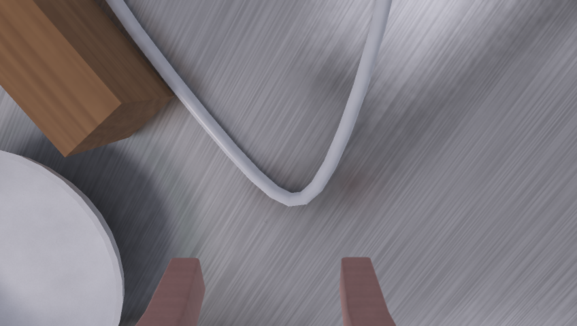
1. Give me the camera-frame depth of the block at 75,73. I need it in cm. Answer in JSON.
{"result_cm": 13.6}
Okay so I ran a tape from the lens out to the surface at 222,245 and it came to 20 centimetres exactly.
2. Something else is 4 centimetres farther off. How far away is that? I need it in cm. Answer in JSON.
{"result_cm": 24}
